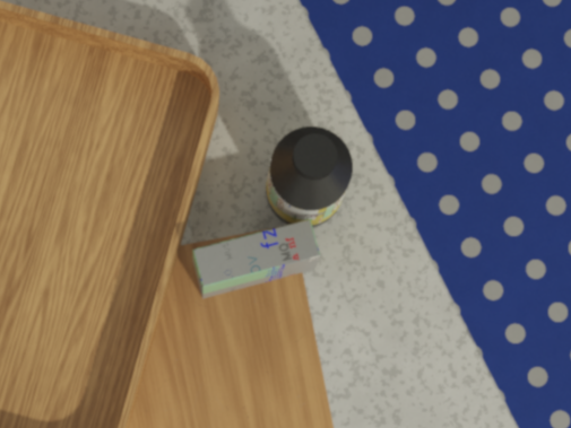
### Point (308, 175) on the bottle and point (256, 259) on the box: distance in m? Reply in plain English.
The vector from point (308, 175) on the bottle to point (256, 259) on the box has a length of 0.09 metres.

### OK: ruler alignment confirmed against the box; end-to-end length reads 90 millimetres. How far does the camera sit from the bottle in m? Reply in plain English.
The camera sees the bottle at a depth of 1.35 metres.

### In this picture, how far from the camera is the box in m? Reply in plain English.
The range from the camera to the box is 1.41 metres.

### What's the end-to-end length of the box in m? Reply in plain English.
The span of the box along its longest direction is 0.09 metres.

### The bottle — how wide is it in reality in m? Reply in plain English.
Width-wise, the bottle comes in at 0.06 metres.

